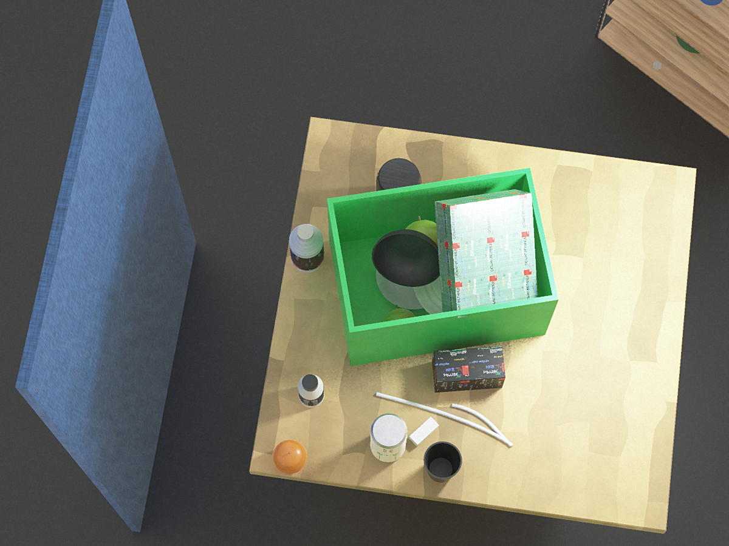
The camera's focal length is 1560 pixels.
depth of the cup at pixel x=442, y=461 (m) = 2.93
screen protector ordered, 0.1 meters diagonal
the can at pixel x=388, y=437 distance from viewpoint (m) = 2.82
